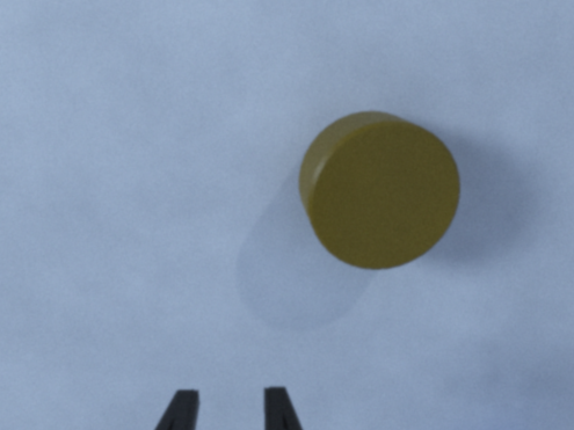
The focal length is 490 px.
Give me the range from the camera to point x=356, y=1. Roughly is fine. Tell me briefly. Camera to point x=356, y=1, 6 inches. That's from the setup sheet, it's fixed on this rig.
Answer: Based on your figure, 6 inches.
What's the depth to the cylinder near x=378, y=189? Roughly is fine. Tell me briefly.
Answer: It's 6 inches away.
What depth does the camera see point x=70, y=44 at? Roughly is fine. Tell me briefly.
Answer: That's 6 inches.
